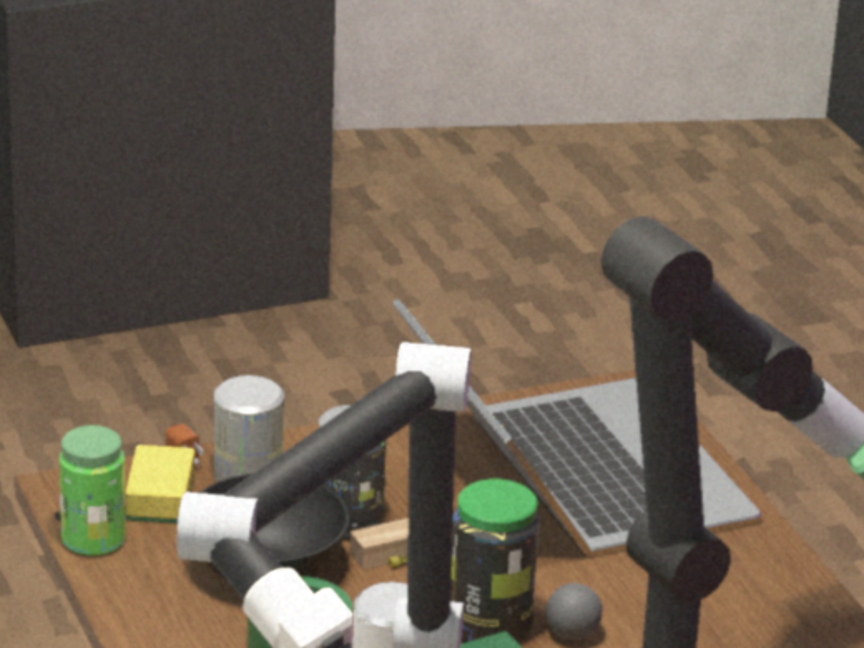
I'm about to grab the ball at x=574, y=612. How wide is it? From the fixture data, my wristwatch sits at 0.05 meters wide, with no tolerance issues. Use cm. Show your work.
Depth ~ 324.1 cm
Endpoints: (545, 611), (602, 611)
Span in pixels = 602 - 545 = 57 px
Focal length ~ 3270 px
Physical span = depth * span in pixels / focal length = 324.1 * 57 / 3270 = 5.6 cm
